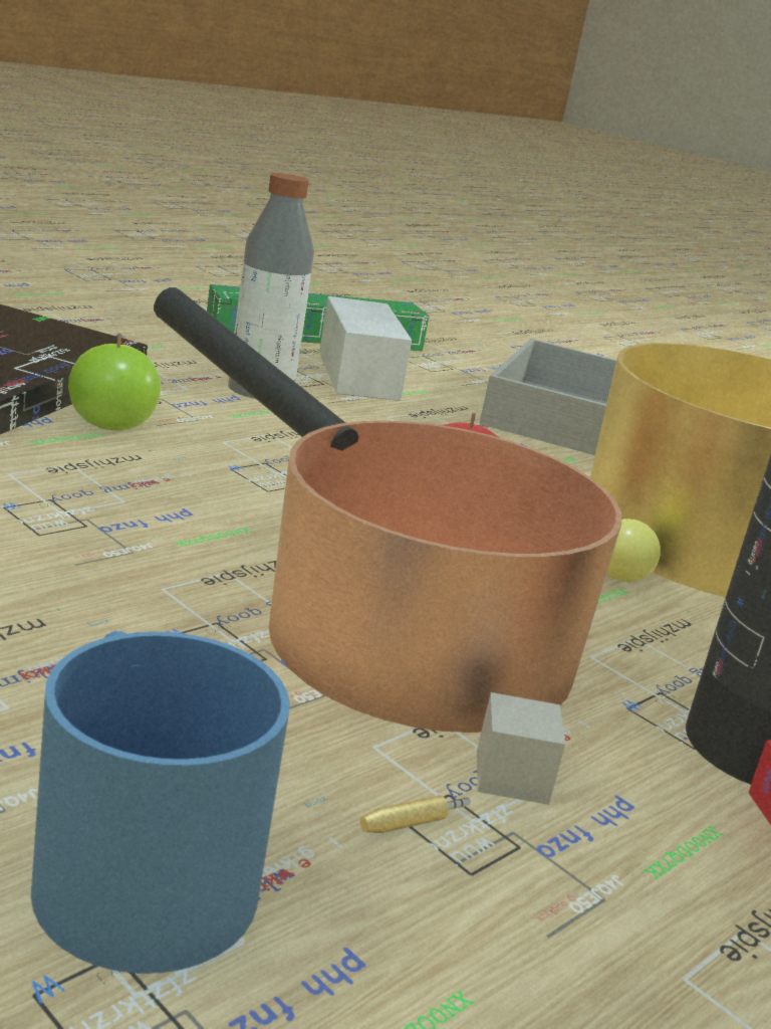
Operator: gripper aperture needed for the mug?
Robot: 3.1 in
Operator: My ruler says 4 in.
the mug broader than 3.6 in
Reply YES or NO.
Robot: YES
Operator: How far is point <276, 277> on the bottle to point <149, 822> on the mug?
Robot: 31.9 in
